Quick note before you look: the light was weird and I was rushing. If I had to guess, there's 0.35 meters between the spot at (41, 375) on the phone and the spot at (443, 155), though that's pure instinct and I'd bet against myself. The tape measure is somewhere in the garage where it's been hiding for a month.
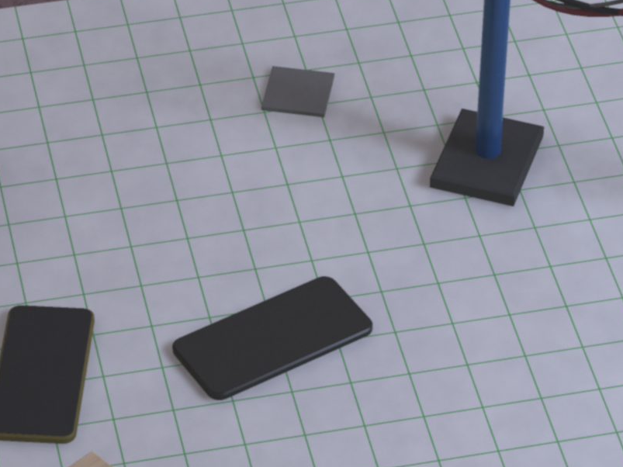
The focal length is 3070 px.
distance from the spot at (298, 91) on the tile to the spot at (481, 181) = 0.2 meters.
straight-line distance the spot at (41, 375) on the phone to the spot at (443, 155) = 0.41 meters.
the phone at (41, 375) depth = 2.43 meters.
